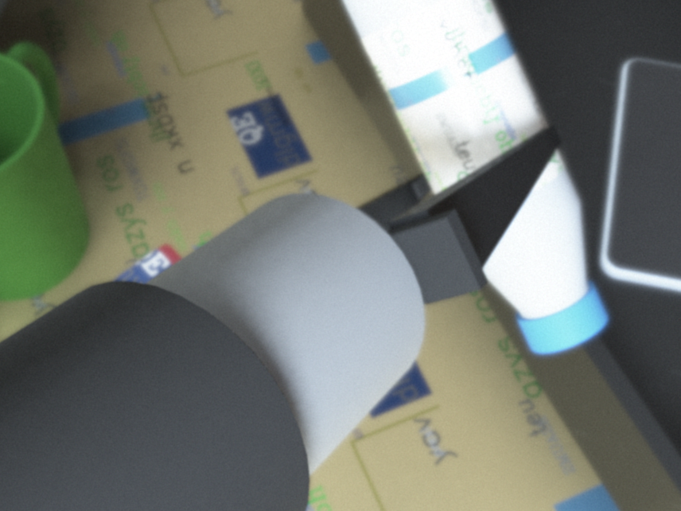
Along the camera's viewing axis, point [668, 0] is 0.7 meters out.
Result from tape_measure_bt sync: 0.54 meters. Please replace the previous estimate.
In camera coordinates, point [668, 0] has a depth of 0.54 meters.
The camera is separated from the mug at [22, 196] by 0.4 meters.
